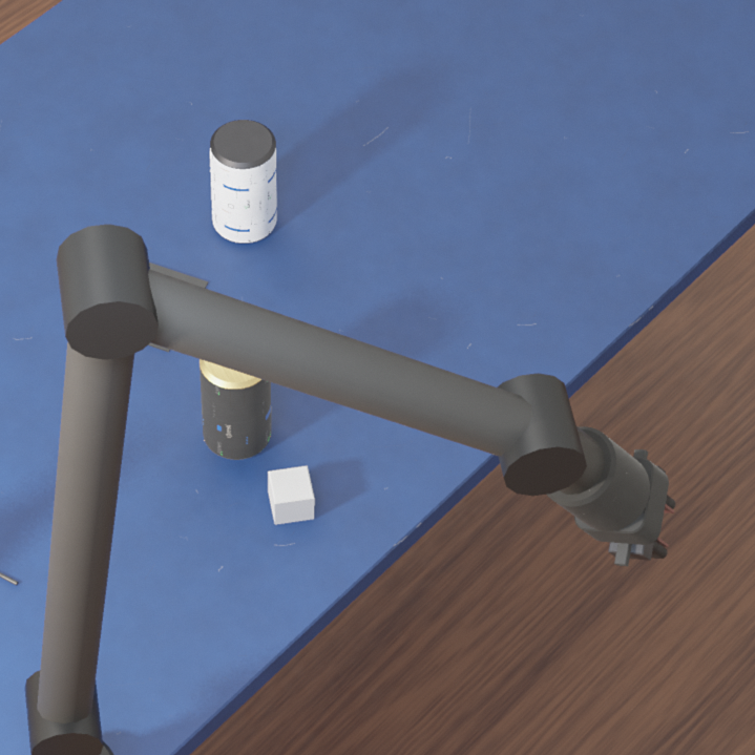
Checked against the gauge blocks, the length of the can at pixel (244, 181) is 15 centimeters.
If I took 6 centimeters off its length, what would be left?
9 centimeters
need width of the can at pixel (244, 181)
7 centimeters
